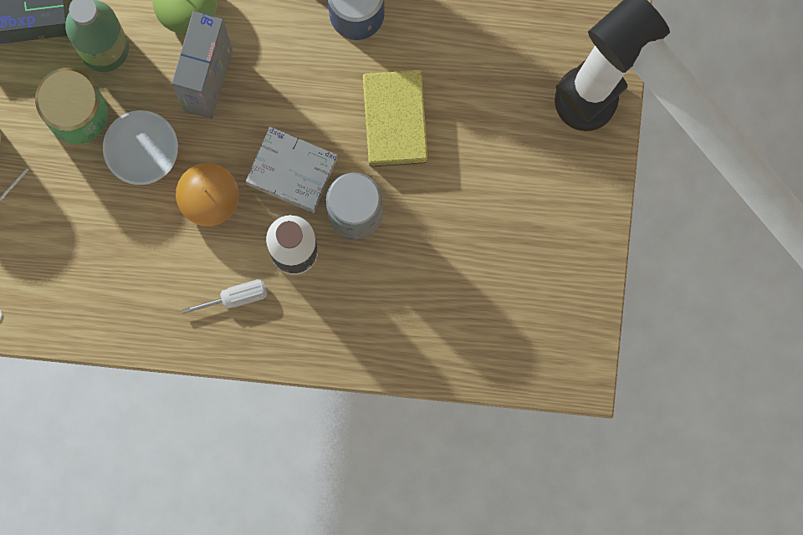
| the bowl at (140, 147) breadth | 0.09 m |
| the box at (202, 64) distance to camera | 3.09 m |
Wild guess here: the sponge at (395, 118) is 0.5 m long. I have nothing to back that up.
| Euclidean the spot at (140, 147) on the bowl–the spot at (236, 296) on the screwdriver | 0.22 m |
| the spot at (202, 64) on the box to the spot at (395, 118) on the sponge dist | 0.27 m |
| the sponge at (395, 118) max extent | 0.11 m |
